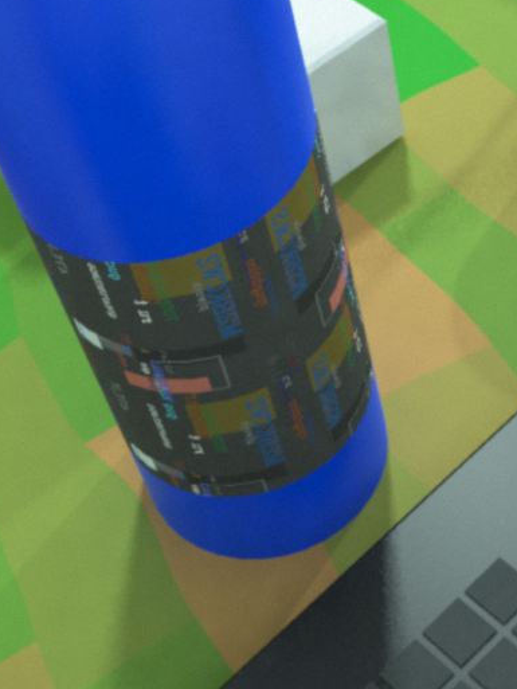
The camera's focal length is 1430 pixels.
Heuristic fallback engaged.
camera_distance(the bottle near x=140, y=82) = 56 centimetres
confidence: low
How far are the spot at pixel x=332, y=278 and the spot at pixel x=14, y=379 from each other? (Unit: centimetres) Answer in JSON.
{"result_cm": 18.8}
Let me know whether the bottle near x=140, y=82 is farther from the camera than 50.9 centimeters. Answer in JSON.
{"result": false}
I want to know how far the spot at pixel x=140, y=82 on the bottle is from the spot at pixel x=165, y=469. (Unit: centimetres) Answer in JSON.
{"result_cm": 16.8}
